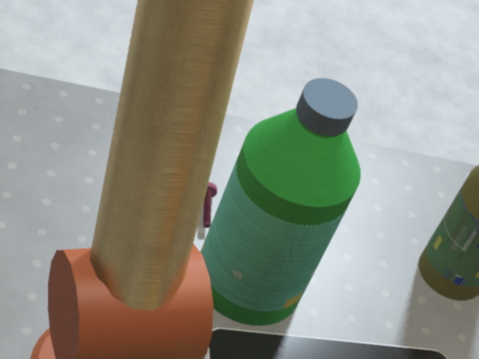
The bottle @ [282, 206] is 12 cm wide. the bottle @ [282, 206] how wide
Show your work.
Real size: about 12.0 cm (as stated)
Answer: 12.0 cm
